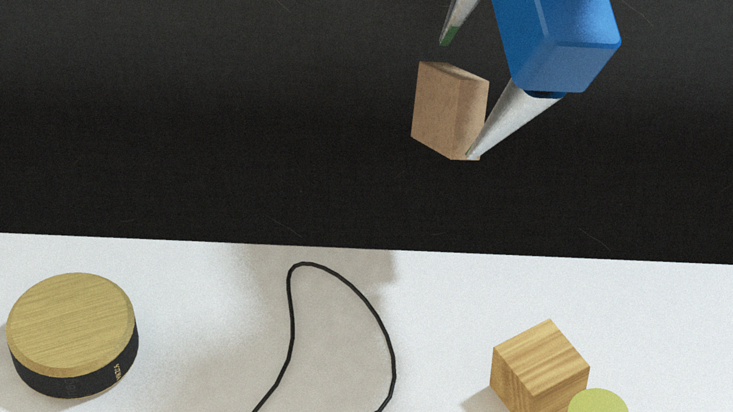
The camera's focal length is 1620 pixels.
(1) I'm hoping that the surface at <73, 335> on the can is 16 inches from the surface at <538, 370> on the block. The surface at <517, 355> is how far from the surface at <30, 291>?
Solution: 12.9 inches
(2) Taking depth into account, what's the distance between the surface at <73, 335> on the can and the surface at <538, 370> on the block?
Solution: 12 inches
